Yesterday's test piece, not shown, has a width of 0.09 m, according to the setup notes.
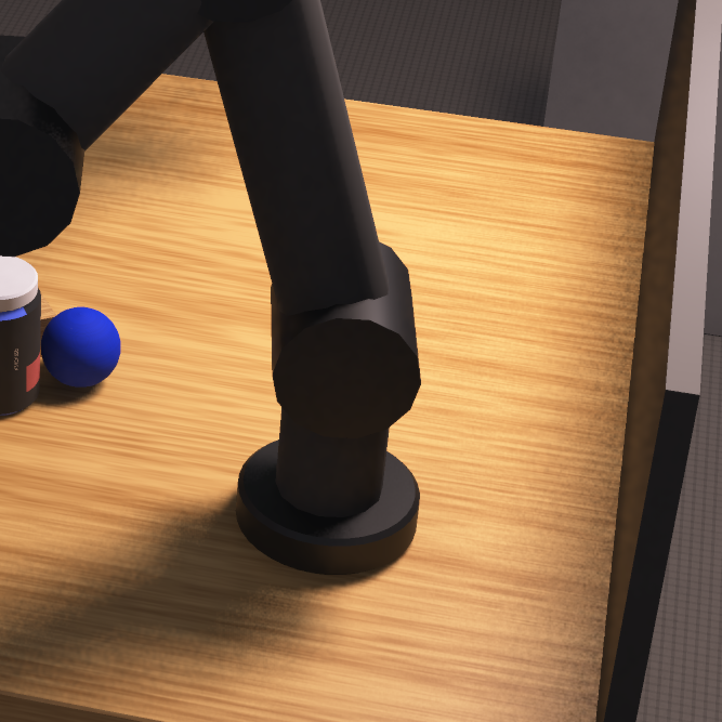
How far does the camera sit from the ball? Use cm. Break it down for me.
True size ≈ 6.5 cm
Edge pixels: (41, 347), (120, 347)
Size in the image = 120 - 41 = 79 px
Focal length ≈ 2430 px
Depth = focal length * true size / size in the image = 2430 * 6.5 / 79 = 199.9 cm
